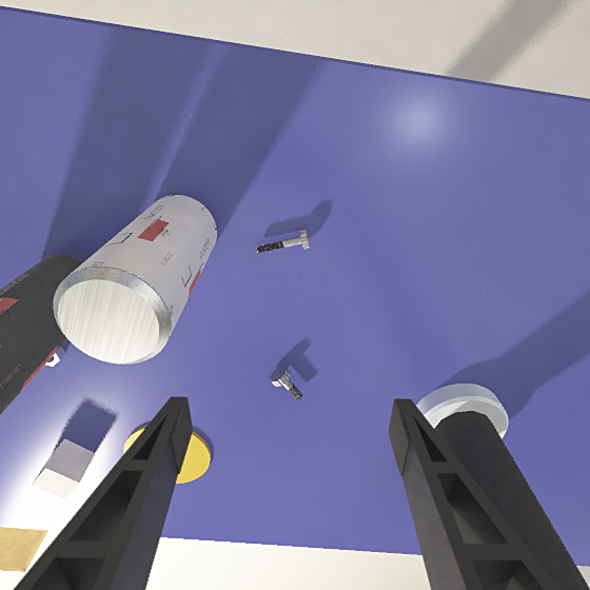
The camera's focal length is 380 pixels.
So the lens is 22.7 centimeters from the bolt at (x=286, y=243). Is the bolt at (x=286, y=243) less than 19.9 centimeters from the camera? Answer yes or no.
No
